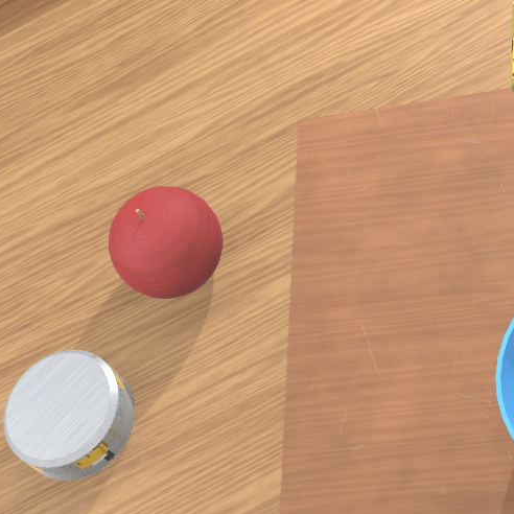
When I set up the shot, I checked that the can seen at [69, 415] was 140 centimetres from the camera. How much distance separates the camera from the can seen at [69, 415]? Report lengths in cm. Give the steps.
Depth: about 140.0 cm (given)
Answer: 140.0 cm
